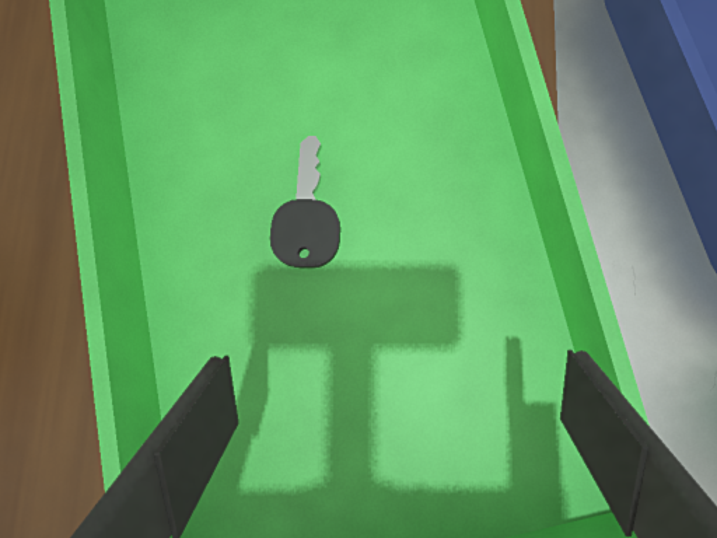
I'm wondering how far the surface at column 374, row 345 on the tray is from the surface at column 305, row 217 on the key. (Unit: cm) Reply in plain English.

About 5.3 cm, straight-line.

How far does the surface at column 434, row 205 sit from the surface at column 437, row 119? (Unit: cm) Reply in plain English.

I get 3.5 cm.

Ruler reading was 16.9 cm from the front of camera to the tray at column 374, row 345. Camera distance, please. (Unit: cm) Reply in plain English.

Depth: 16.9 cm.

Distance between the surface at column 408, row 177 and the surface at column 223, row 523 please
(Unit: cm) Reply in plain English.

14.1 cm

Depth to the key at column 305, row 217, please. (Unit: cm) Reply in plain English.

That's 17.6 cm.

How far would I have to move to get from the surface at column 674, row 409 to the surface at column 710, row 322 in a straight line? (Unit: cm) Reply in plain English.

It comes to 3.5 cm.

